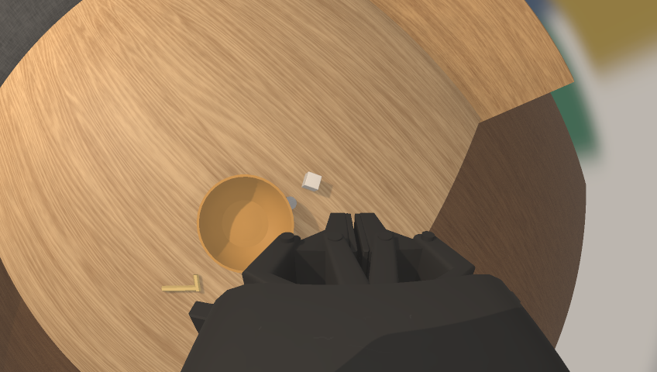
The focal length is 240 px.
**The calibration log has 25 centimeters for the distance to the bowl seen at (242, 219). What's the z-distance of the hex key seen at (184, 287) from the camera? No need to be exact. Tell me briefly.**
Depth: 21 centimeters.

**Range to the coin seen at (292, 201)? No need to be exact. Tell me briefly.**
Depth: 27 centimeters.

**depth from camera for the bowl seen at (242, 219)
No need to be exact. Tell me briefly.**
25 centimeters, as you mentioned.

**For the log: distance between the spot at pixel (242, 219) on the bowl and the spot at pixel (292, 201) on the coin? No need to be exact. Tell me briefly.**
6 centimeters

